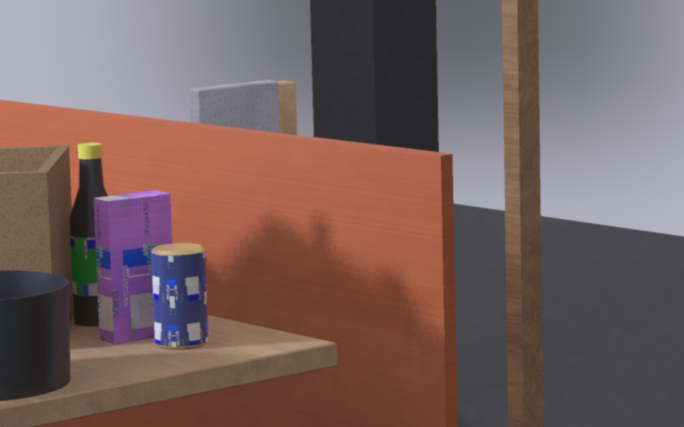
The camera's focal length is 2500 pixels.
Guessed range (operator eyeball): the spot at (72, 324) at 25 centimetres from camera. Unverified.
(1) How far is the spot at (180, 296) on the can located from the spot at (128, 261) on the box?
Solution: A straight line from the spot at (180, 296) on the can to the spot at (128, 261) on the box would be 10 centimetres long.
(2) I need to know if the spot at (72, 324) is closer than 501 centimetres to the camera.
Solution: Yes
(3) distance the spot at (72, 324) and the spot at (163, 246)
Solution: A string stretched from the spot at (72, 324) to the spot at (163, 246) would measure 23 centimetres.
